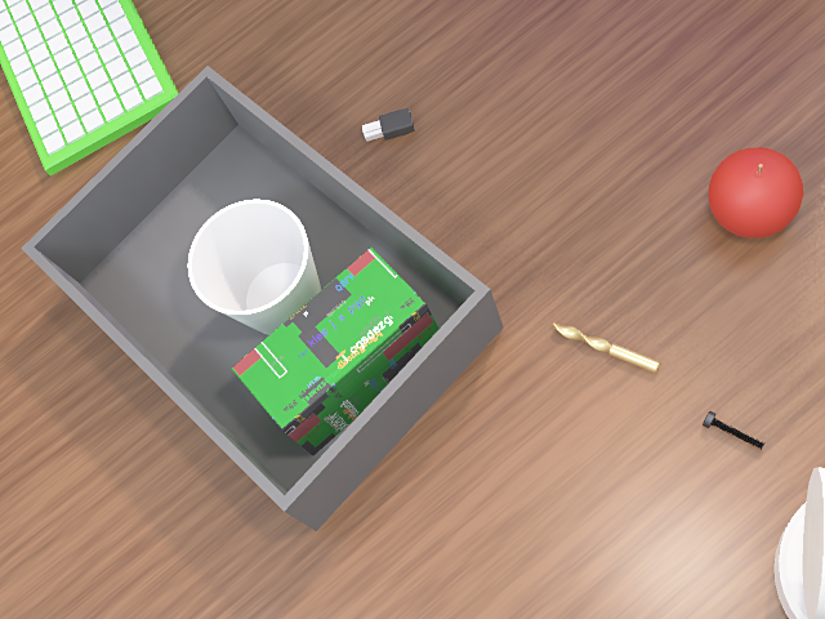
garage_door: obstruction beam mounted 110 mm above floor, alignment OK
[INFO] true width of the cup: 87 mm.
